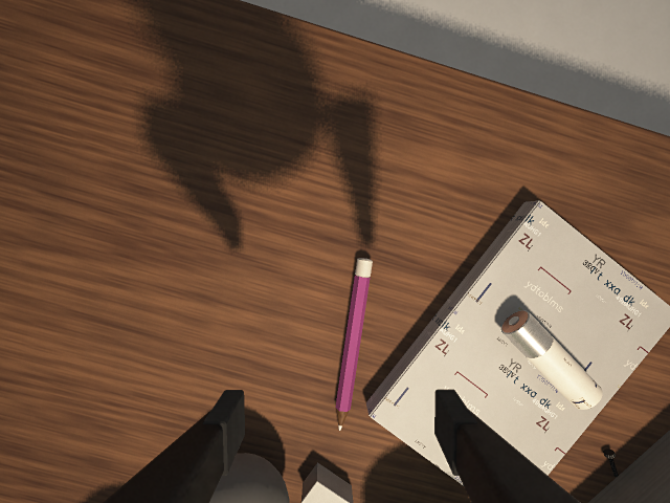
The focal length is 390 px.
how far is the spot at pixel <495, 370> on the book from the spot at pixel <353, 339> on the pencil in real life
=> 9.8cm
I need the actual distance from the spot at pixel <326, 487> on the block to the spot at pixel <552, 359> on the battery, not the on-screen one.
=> 17cm
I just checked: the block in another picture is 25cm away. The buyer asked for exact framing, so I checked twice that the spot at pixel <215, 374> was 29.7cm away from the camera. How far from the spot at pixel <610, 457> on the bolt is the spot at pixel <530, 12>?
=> 105.8cm
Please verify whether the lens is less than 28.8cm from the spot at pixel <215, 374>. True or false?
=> false
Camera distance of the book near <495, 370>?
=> 28.1cm
